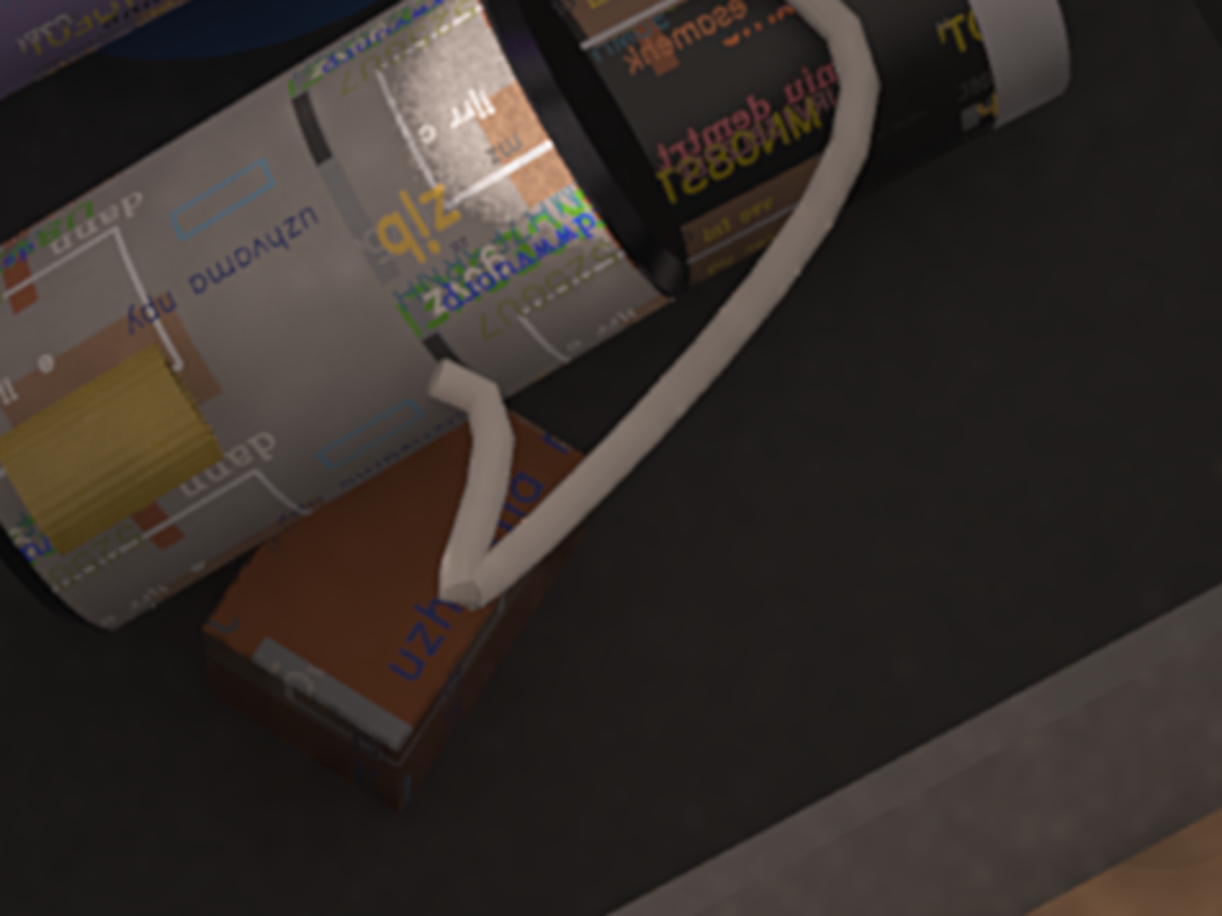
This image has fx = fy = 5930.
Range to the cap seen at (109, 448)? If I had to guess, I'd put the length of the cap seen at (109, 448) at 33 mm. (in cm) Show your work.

Real size ≈ 3.2 cm
Opposite edges: (23, 501), (192, 398)
Size in the image = √((192 − 23)² + (501 − 398)²) = 198 px
Depth = focal length × real size / size in the image = 5930 × 3.2 / 198 = 95.8 cm
